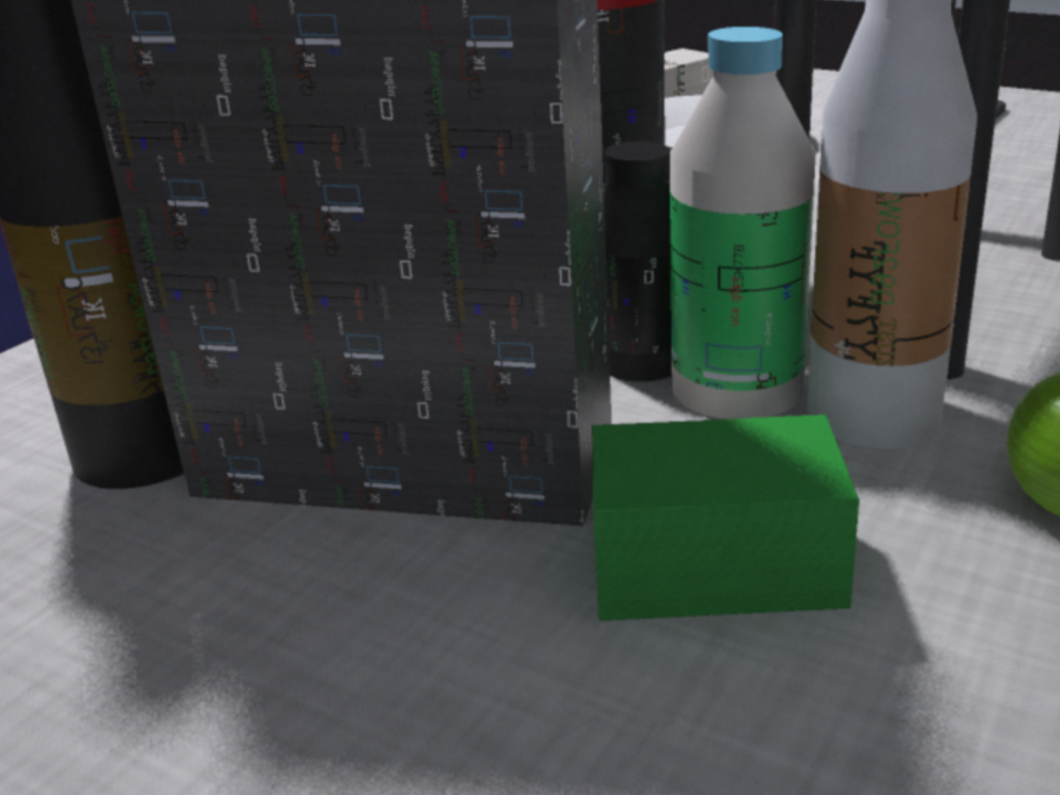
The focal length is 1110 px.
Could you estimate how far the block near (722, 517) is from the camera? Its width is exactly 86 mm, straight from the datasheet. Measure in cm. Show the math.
Physical size = 8.6 cm (given)
Opposite edges: (595, 523), (857, 511)
Size in the image = sqrt((857 - 595)^2 + (523 - 511)^2) = 262 px
Distance = focal length * physical size / size in the image = 1110 * 8.6 / 262 = 36.4 cm
